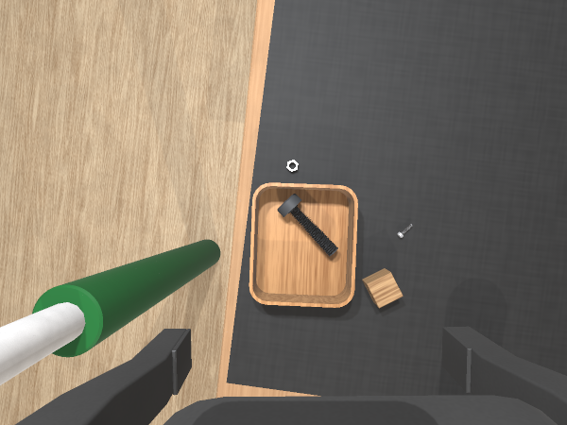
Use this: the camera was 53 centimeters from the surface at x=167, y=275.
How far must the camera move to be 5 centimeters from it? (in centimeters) Going by the figure you gave, it's 48 centimeters.
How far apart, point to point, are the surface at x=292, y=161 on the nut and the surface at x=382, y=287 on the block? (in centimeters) It comes to 14 centimeters.
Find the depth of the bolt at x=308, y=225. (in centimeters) That's 33.6 centimeters.
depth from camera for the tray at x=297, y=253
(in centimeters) It's 35.1 centimeters away.
